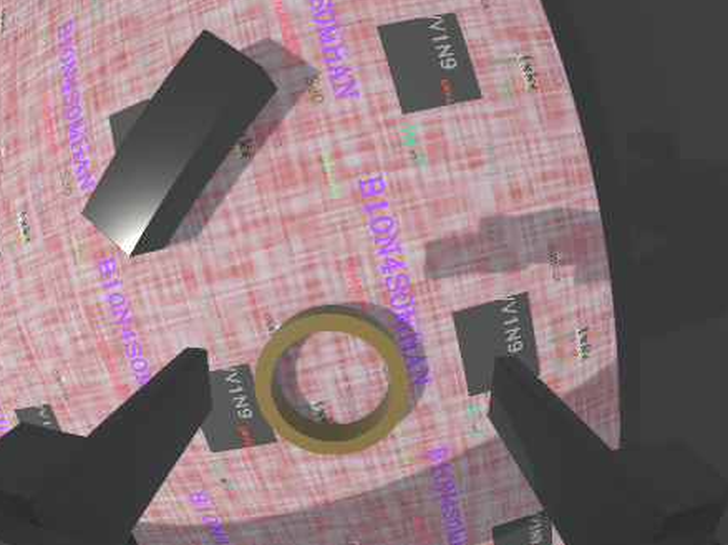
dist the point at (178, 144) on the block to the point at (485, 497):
32.8 centimetres.
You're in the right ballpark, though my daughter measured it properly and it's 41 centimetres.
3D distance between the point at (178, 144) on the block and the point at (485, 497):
41 centimetres.
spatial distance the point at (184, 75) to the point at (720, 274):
81.4 centimetres.
